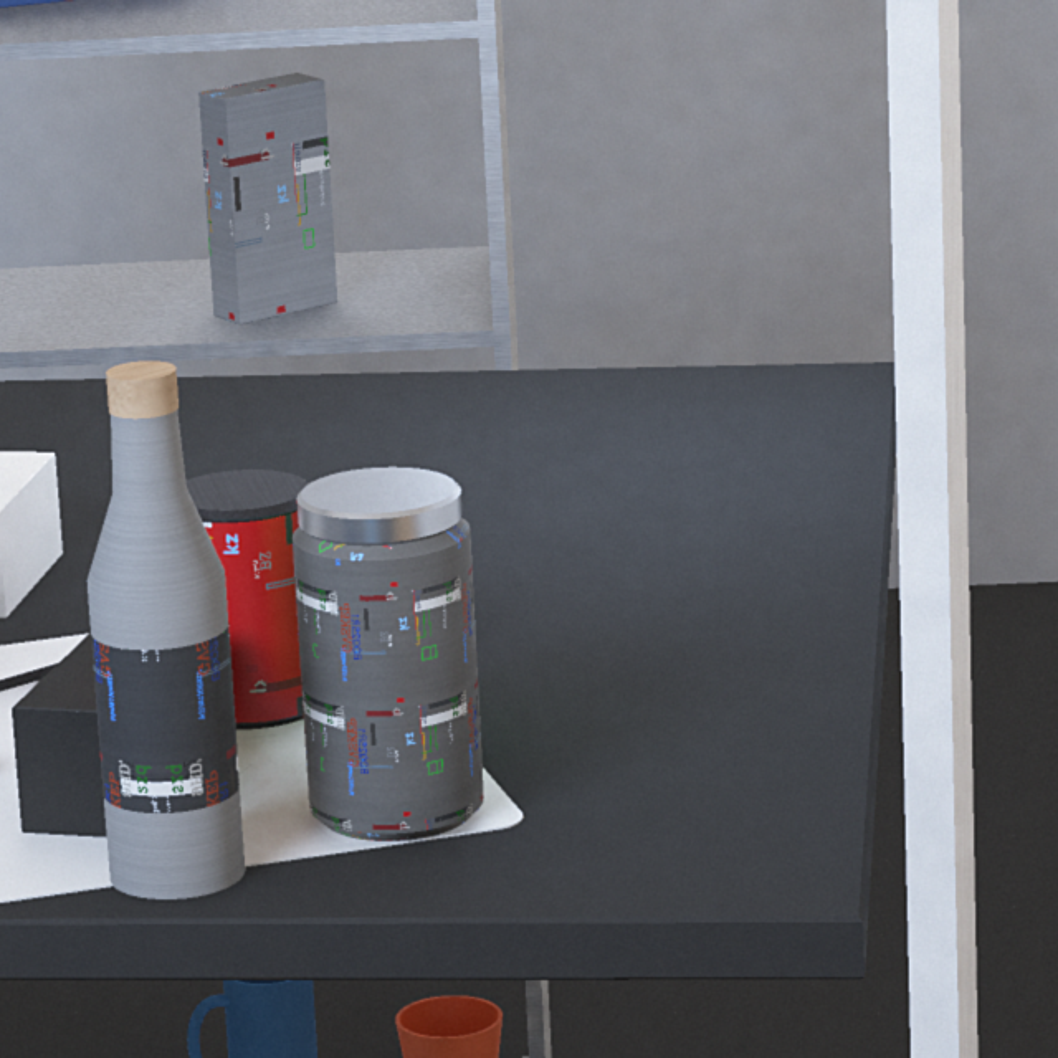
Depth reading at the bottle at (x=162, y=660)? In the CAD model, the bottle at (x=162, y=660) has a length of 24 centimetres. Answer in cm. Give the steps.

Real span ~ 24.0 cm (as stated)
Edges: (140, 363), (179, 899)
Apparent span = sqrt((179 - 140)**2 + (899 - 363)**2) = 537 px
Focal length ~ 4740 px
Distance from the camera = focal length * real span / apparent span = 4740 * 24.0 / 537 = 211.8 cm
